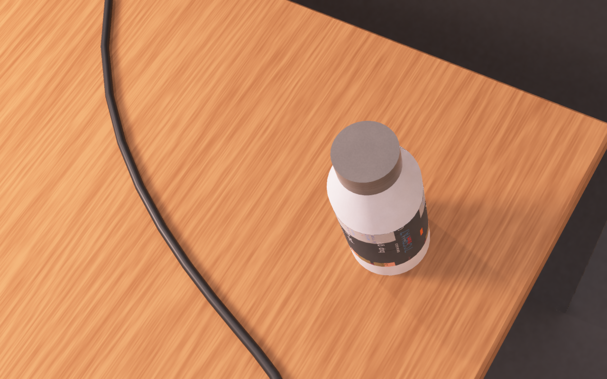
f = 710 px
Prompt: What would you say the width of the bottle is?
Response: 4.3 centimetres.

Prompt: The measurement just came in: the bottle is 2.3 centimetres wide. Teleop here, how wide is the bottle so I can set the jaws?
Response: 2.3 centimetres.

